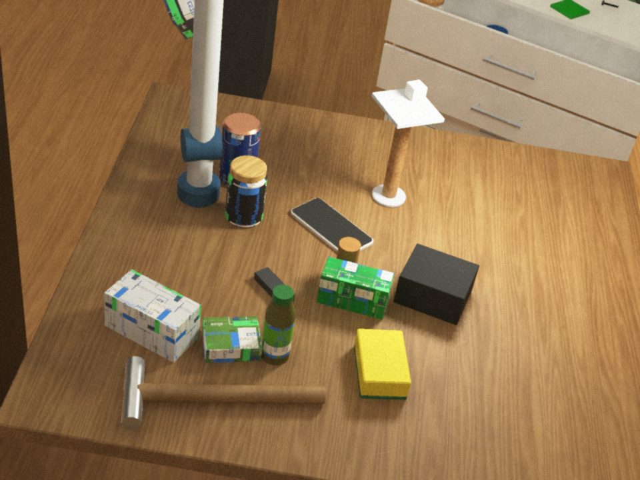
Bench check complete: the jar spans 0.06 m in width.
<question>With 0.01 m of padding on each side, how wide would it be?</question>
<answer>0.08 m.</answer>
